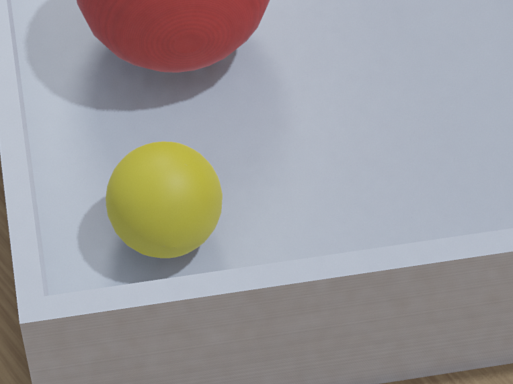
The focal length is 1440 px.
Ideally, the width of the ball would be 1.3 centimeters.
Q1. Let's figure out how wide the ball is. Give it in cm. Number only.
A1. 3.9

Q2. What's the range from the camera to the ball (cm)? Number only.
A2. 46.9

